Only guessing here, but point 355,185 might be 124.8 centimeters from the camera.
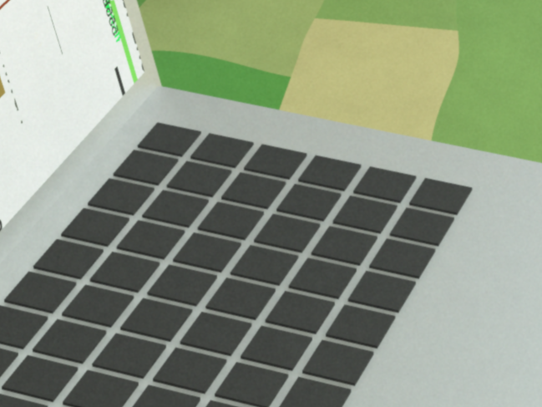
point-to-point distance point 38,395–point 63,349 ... 2.2 centimeters
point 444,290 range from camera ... 66.8 centimeters
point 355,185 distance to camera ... 71.8 centimeters
